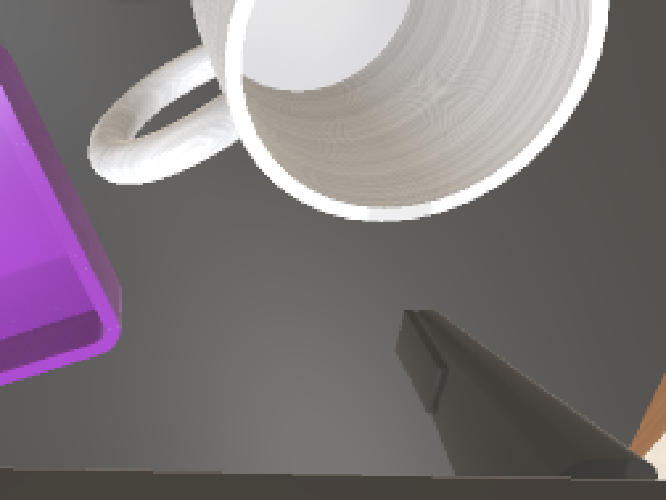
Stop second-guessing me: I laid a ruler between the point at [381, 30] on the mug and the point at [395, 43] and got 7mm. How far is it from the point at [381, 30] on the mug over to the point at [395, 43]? 7mm.
